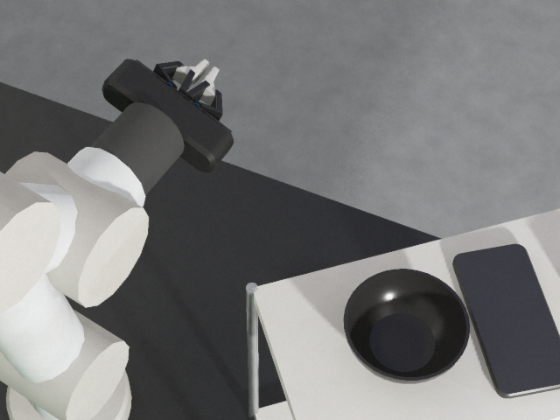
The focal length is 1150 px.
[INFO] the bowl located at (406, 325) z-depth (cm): 102.6
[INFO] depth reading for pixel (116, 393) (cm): 126.6
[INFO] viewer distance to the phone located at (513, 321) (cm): 102.5
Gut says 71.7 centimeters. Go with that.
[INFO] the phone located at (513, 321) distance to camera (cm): 102.5
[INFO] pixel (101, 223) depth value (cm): 99.8
